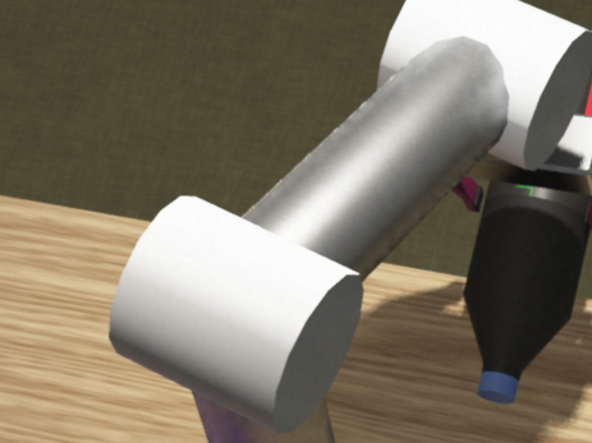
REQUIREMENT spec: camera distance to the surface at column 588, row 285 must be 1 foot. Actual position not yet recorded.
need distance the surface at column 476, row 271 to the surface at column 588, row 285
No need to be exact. Just about 3 feet.
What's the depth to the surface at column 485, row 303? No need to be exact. About 7 feet from the camera.
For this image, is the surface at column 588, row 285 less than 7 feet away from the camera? no
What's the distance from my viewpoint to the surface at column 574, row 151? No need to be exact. I'd say 7 feet.
